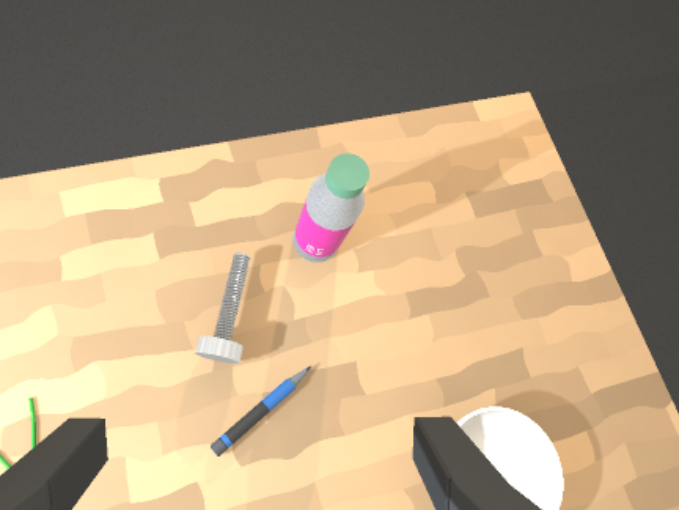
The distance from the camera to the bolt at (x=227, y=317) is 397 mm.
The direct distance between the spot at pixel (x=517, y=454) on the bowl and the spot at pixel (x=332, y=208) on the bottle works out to 279 mm.
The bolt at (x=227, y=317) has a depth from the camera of 397 mm.
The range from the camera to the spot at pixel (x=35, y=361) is 372 mm.
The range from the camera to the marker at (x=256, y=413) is 389 mm.
